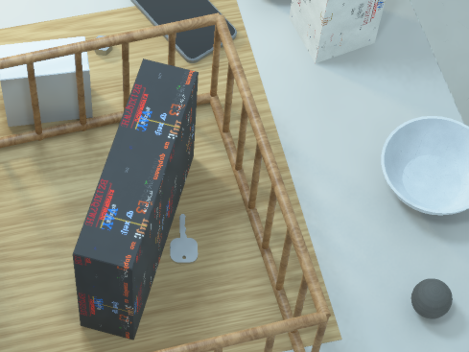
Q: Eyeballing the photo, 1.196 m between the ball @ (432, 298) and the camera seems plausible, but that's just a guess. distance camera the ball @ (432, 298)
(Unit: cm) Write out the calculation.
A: Actual size ~ 3.8 cm
Endpoints: (411, 298), (452, 298)
Size in pixels = 452 - 411 = 41 px
Focal length ~ 1310 px
Distance = focal length * actual size / size in pixels = 1310 * 3.8 / 41 = 121.4 cm
